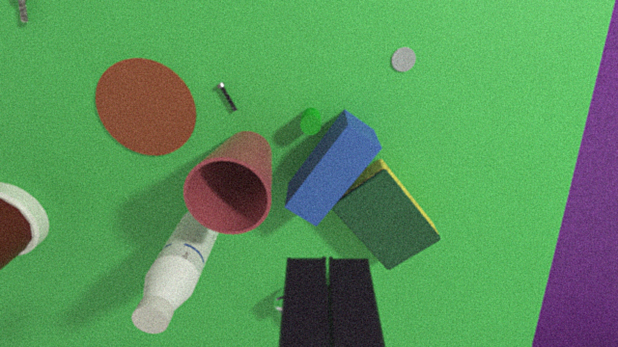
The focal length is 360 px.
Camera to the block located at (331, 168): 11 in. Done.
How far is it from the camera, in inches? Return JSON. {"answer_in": 11}
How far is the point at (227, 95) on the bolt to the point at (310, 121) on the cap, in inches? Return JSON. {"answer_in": 2.9}
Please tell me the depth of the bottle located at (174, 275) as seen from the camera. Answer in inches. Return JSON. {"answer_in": 10.7}
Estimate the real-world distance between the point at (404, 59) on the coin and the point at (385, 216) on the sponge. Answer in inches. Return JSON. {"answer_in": 5.2}
